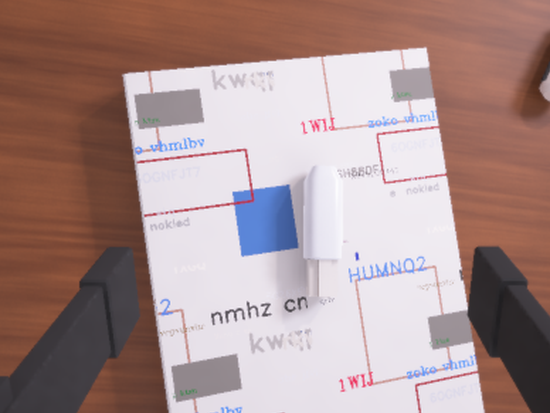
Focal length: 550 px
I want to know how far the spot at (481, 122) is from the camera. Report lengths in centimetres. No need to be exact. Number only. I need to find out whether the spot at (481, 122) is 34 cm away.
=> 27
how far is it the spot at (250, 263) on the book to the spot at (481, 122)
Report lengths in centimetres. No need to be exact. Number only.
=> 14
